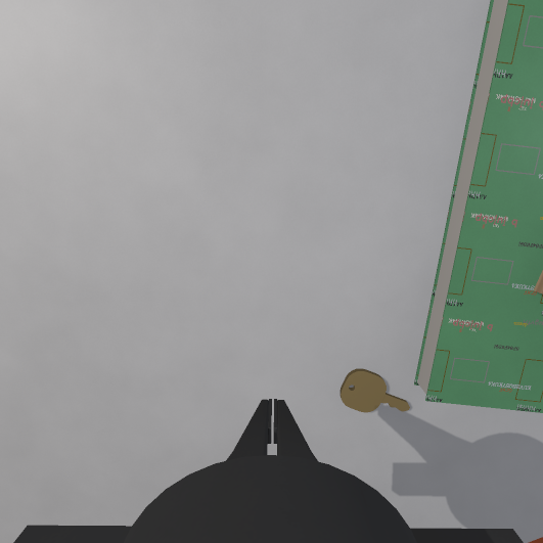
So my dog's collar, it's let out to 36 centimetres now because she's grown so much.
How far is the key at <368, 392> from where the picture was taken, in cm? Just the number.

23.5

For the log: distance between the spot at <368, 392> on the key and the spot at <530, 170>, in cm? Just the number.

15.8

